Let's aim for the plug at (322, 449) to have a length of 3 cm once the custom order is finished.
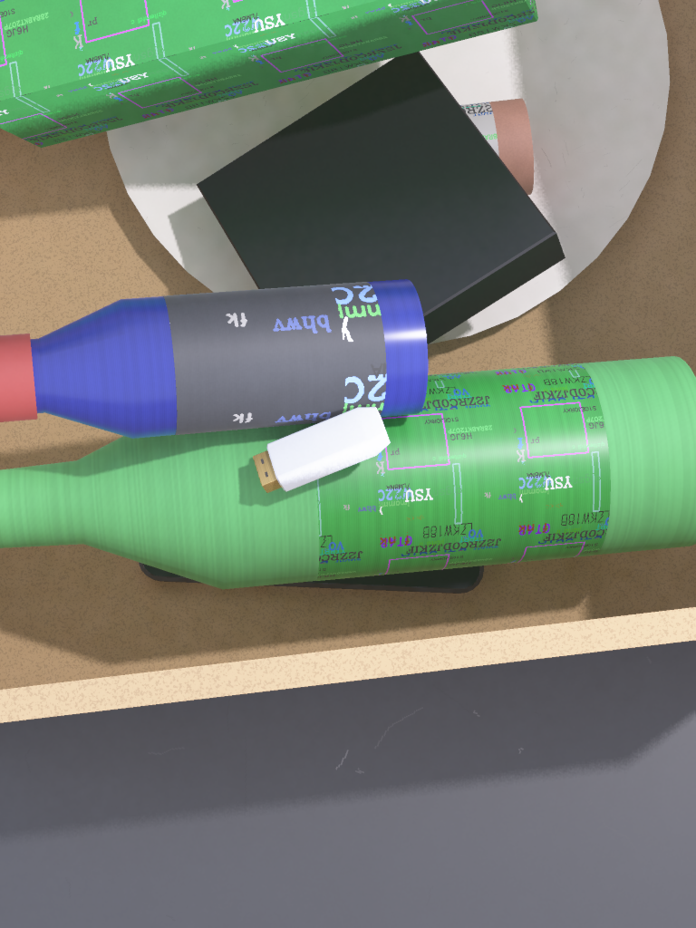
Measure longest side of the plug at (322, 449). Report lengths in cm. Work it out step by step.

Distance from the camera ~ 55.6 cm
Opposite edges: (258, 475), (383, 424)
Apparent size = sqrt((383 - 258)**2 + (475 - 424)**2) = 135 px
Focal length ~ 1580 px
Physical size = distance from the camera * apparent size / focal length = 55.6 * 135 / 1580 = 4.8 cm
